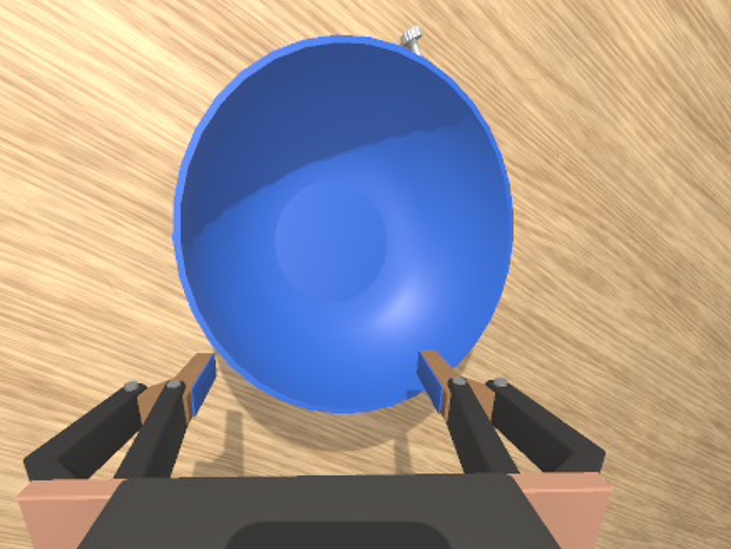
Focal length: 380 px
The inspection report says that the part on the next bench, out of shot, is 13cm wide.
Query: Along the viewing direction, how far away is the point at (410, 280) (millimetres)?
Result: about 253 millimetres
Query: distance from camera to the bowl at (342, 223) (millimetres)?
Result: about 238 millimetres
